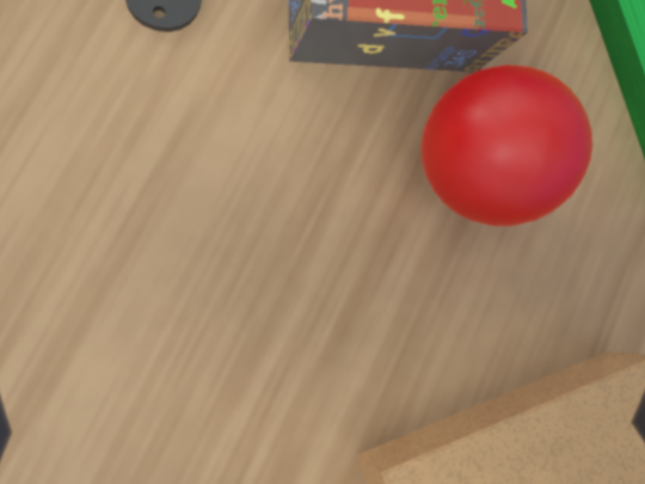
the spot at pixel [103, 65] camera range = 19 centimeters.
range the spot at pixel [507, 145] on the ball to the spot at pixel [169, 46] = 10.6 centimeters.
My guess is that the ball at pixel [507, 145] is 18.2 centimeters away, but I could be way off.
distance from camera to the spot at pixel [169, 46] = 19.6 centimeters.
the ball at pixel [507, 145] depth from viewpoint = 17.1 centimeters.
